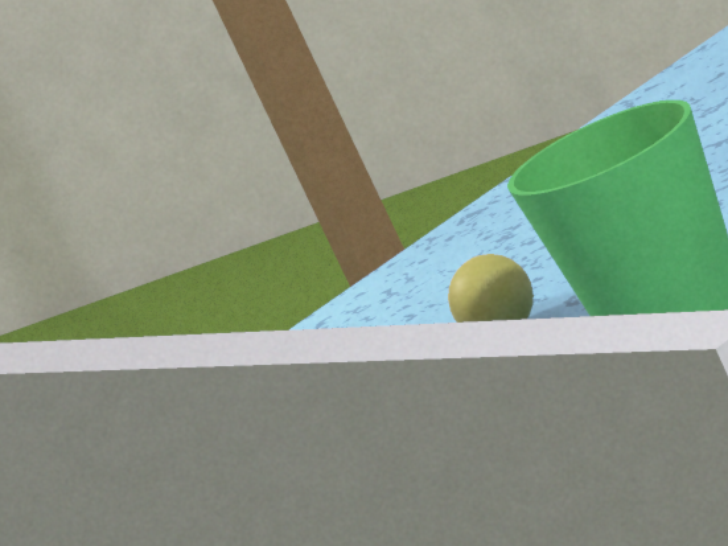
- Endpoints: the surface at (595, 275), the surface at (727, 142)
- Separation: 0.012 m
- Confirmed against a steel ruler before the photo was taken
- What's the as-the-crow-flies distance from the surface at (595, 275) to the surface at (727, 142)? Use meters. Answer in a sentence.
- Roughly 0.32 m. The 0.012 m figure must have the wrong number or unit.
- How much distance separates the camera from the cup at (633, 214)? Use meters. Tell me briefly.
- Depth: 1.91 m.
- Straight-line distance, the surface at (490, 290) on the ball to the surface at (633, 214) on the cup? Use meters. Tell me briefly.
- Just about 0.17 m.
